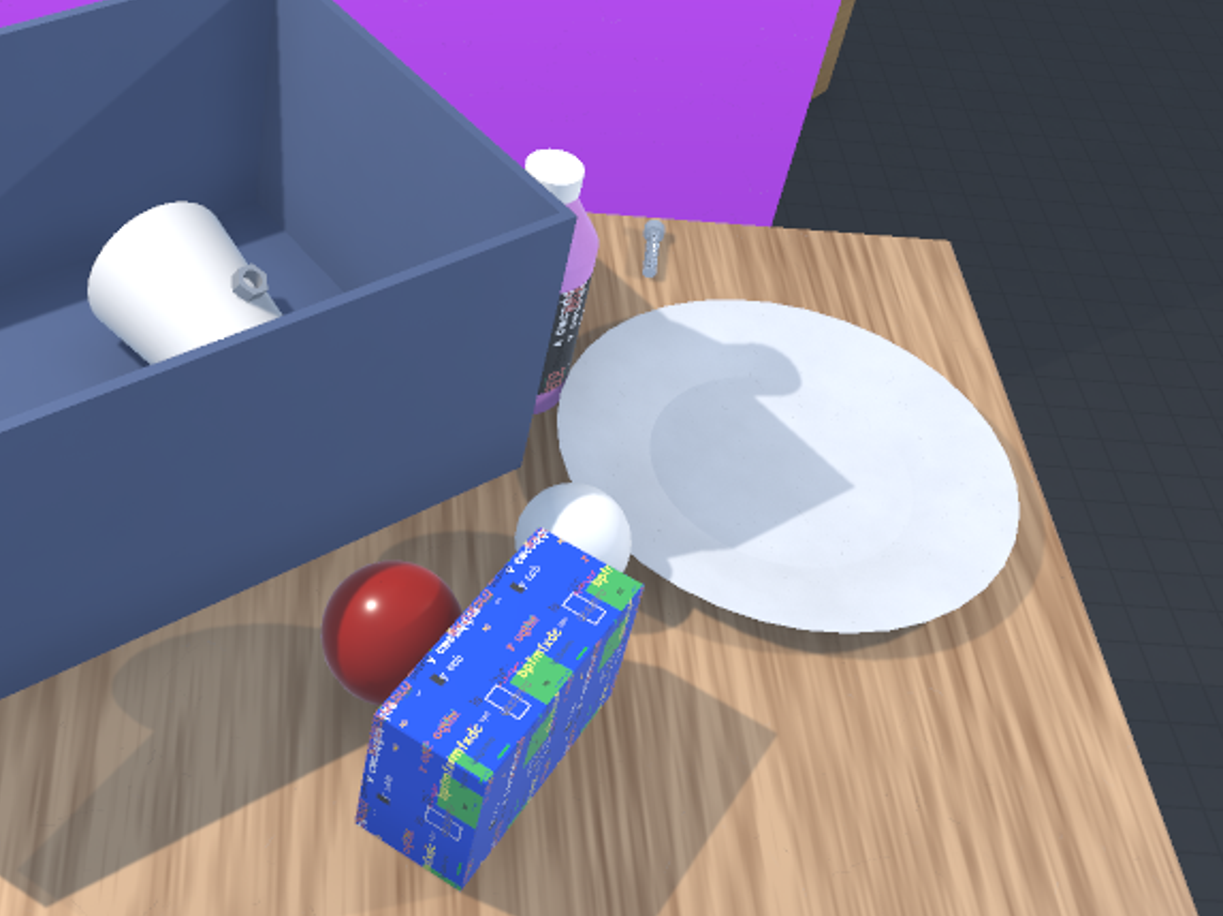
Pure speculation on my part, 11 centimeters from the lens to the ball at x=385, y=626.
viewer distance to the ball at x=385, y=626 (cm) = 86.2
